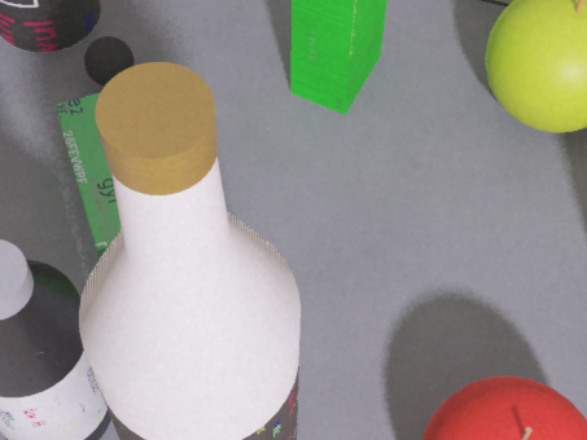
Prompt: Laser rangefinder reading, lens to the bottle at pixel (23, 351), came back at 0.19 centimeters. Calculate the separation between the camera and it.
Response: That 0.19 centimeters doesn't fit this picture. I'd estimate 44.2 centimeters.

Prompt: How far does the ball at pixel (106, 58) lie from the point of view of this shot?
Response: About 63 centimeters.

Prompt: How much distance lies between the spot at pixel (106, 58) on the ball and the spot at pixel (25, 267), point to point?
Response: About 23.2 centimeters.

